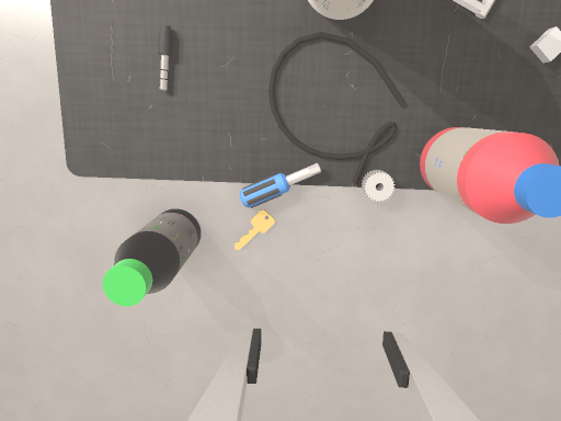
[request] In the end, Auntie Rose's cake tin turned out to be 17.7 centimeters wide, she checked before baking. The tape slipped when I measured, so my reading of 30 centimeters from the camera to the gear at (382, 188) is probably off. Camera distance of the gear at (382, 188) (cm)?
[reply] 35.8 centimeters
